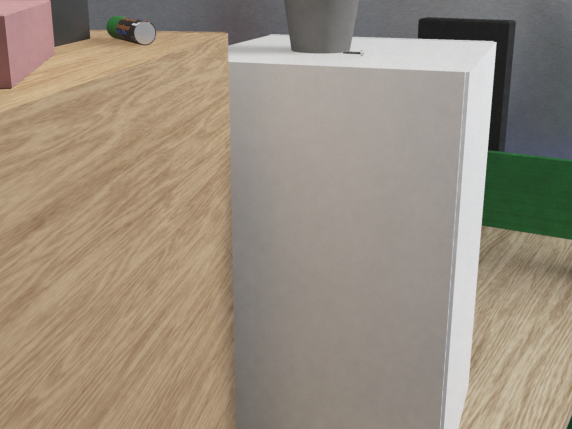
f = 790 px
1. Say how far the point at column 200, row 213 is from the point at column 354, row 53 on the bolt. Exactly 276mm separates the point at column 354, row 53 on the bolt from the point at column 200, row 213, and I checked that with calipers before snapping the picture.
276mm
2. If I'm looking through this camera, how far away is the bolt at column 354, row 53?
815mm
